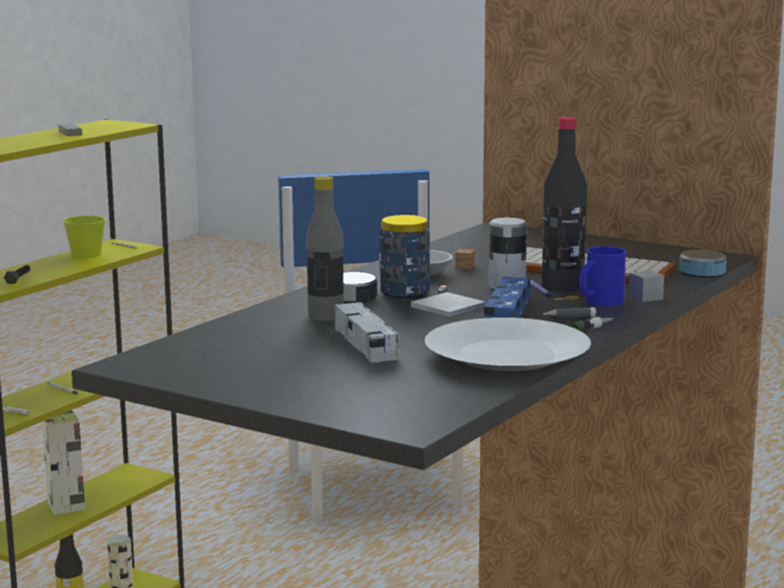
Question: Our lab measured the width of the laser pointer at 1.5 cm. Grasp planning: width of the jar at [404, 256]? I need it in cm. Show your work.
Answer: Distance ≈ 251.2 cm
Endpoints: (380, 256), (429, 256)
Size in the image = 429 - 380 = 49 px
Focal length ≈ 1460 px
True size = distance × size in the image / focal length = 251.2 × 49 / 1460 = 8.4 cm
